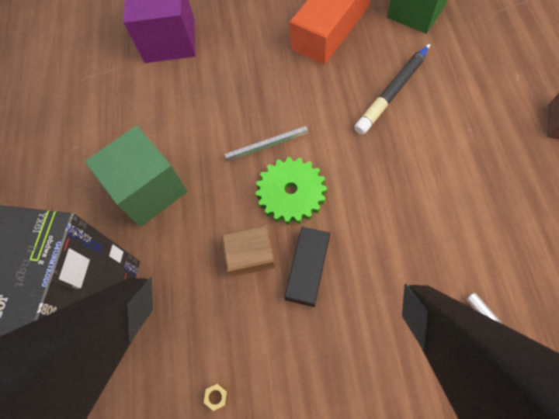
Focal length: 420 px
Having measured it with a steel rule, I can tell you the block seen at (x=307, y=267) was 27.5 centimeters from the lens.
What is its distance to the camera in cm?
Depth: 27.5 centimeters.
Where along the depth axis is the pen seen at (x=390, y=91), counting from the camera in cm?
The depth is 32.5 centimeters.
